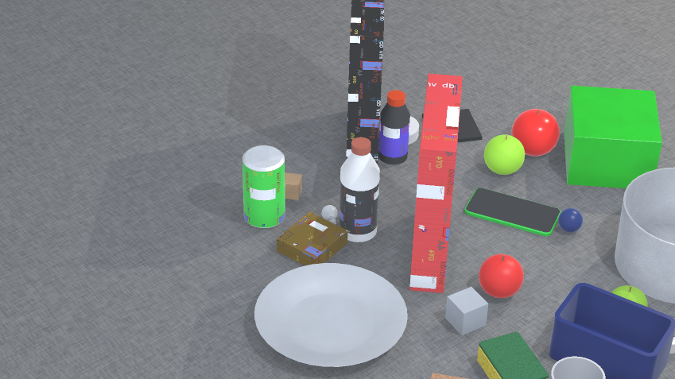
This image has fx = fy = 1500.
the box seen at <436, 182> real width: 0.05 m.
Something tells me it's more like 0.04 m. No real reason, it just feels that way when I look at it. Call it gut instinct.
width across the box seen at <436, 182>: 0.05 m.
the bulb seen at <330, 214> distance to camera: 2.4 m.
